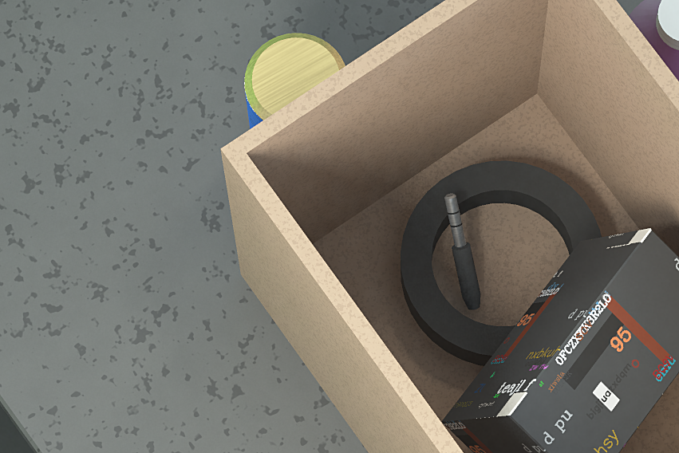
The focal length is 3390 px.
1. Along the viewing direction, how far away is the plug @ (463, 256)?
1.81 m
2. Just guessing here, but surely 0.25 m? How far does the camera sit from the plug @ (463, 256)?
1.81 m
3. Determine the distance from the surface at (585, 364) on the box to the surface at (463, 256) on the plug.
0.14 m
